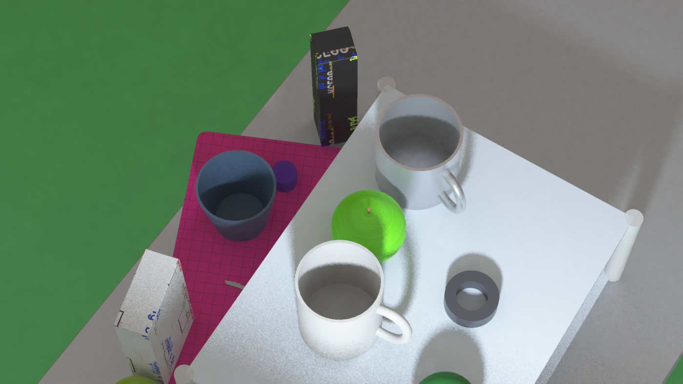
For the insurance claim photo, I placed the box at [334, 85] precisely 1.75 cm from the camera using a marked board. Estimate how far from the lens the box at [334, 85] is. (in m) Roughly 1.75 meters. The 1.75 cm figure must have the wrong number or unit.
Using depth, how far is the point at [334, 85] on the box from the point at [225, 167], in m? 0.16 meters
